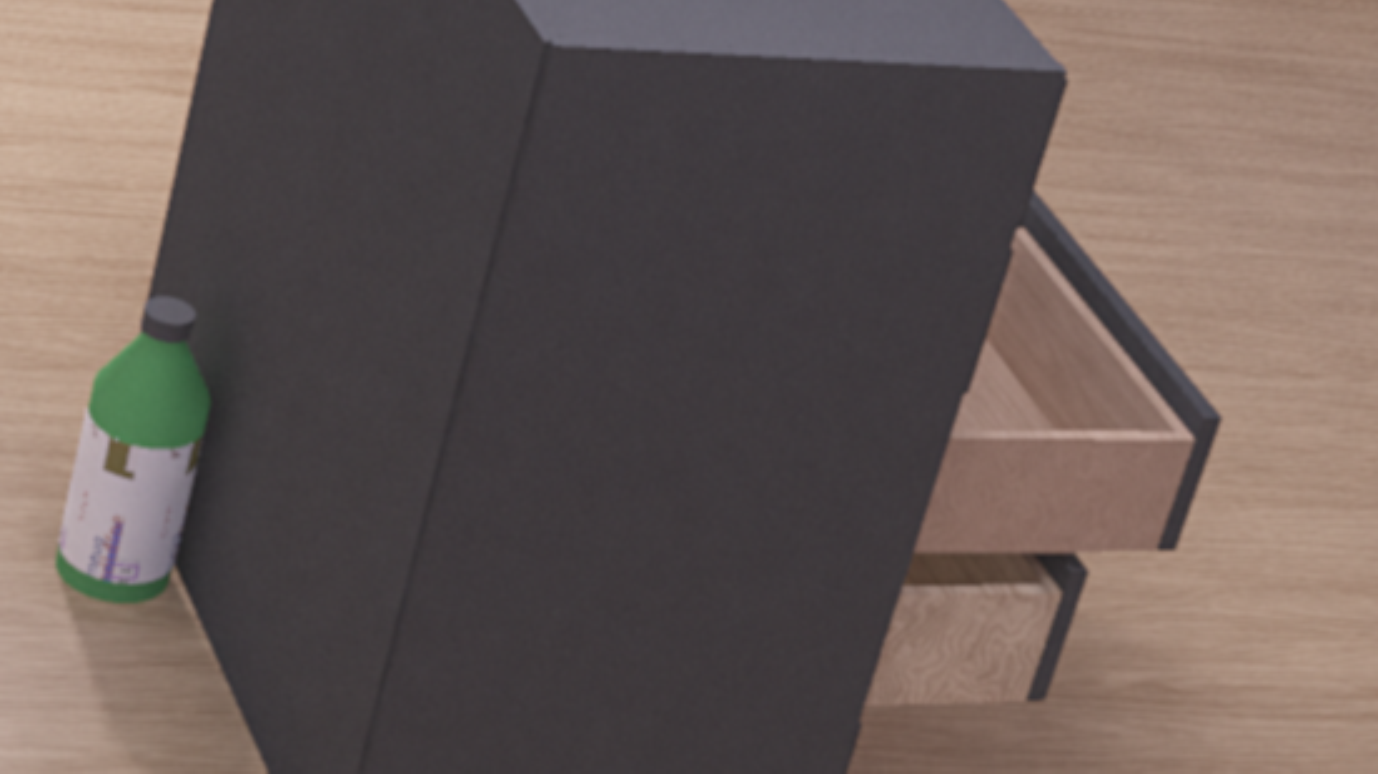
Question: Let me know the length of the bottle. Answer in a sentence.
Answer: The longest visible dimension of the bottle is 0.19 m.

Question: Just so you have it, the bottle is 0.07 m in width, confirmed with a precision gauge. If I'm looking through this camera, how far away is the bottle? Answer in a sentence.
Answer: The bottle is at a depth of 2.54 m.

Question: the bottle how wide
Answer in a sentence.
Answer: The width of the bottle is 0.07 m.

